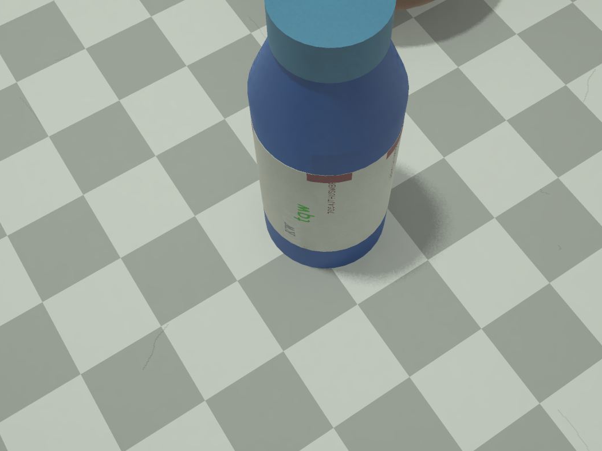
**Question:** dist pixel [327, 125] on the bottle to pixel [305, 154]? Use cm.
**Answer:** Approx. 1.2 cm.

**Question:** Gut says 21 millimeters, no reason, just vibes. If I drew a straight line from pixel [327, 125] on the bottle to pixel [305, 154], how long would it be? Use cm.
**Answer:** Approx. 1.2 cm.

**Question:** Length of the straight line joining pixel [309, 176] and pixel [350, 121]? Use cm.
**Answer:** Approx. 2.4 cm.

